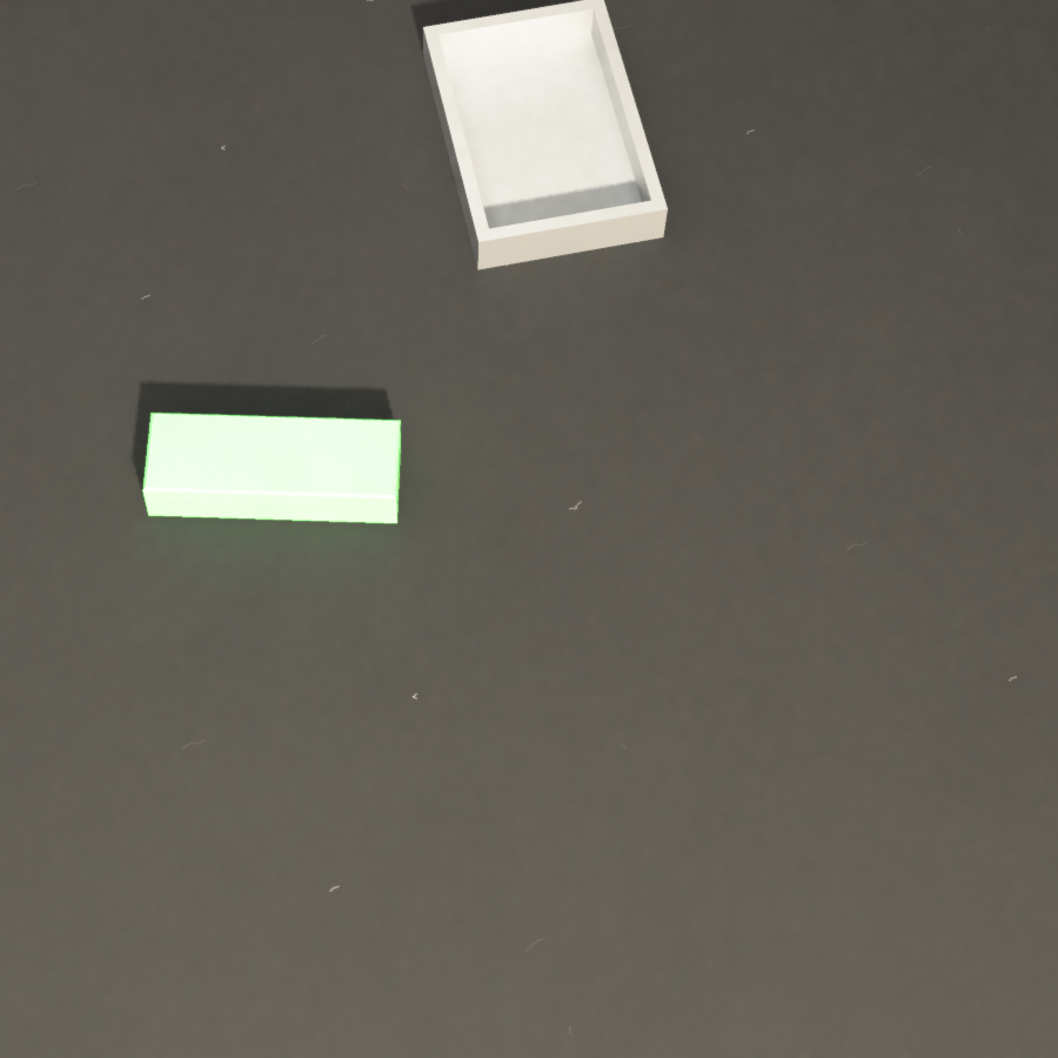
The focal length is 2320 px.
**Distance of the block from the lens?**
Measured from the camera, the block is 0.737 metres away.

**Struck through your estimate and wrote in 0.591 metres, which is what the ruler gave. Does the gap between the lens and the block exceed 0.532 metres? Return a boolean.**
true

